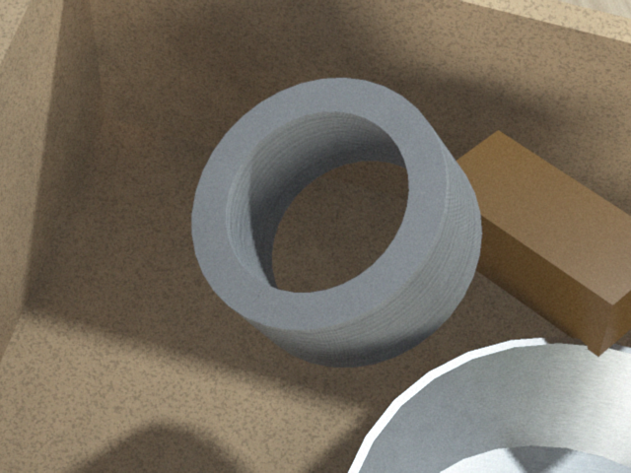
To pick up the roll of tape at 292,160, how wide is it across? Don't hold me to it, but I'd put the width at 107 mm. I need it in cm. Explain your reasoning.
Distance from the camera ≈ 64.4 cm
Edge pixels: (237, 121), (440, 324)
Span in pixels = √((440 − 237)² + (324 − 121)²) = 287 px
Focal length ≈ 1620 px
Real span = distance from the camera × span in pixels / focal length = 64.4 × 287 / 1620 = 11.4 cm
